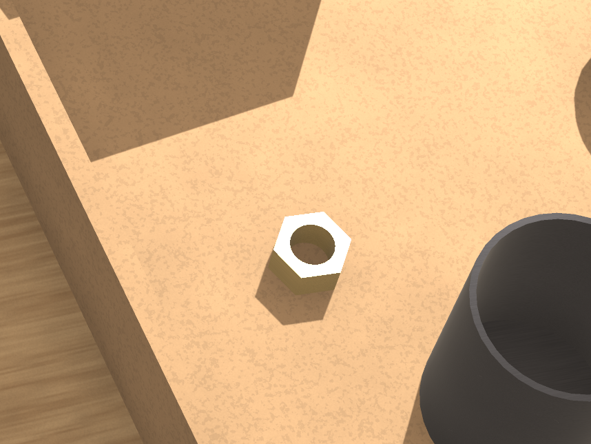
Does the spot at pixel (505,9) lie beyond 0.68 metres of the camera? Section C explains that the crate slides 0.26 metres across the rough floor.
Yes.
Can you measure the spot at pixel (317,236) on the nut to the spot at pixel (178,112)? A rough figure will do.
It comes to 0.09 metres.
